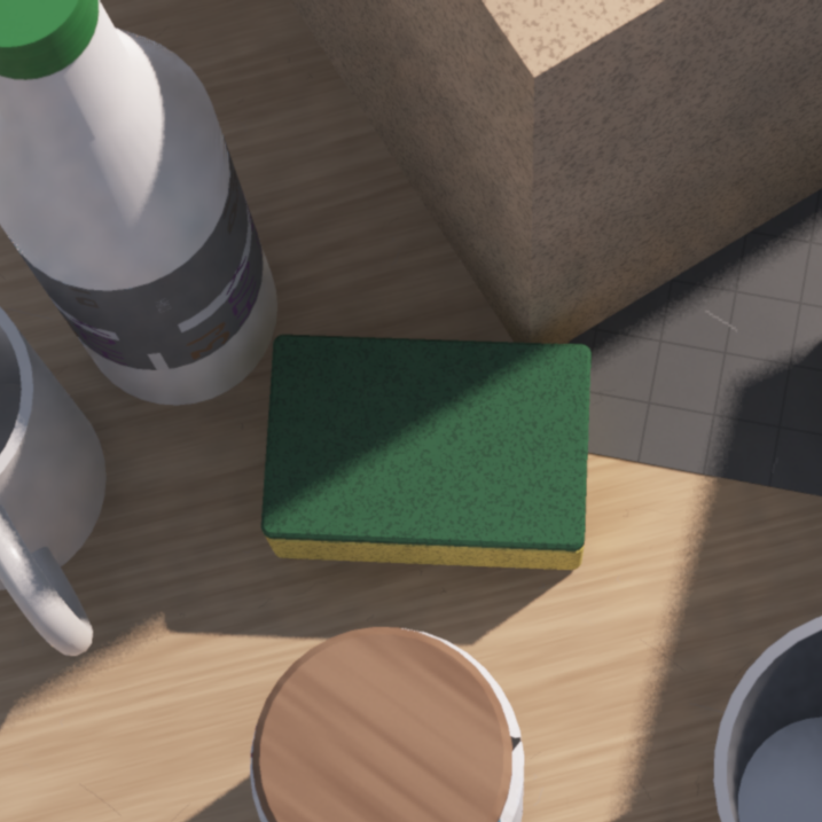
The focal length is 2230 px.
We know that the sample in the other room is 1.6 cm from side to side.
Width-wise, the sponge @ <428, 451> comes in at 9 cm.
